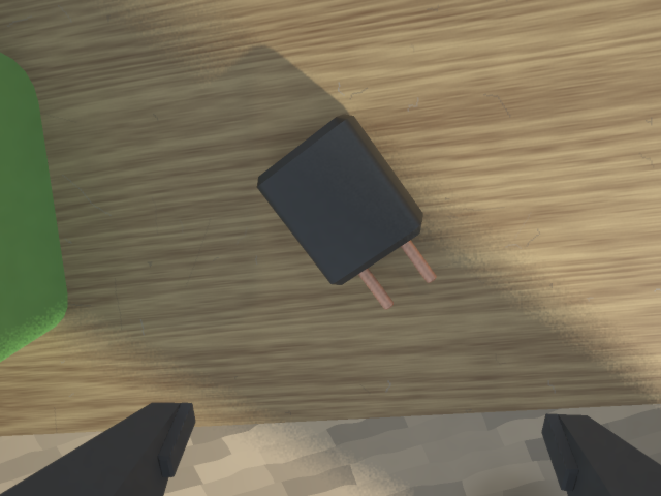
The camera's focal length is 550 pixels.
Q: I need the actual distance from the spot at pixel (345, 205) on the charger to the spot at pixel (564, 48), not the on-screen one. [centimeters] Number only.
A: 8.8
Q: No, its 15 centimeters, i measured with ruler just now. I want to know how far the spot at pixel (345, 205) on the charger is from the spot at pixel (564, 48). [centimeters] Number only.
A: 15
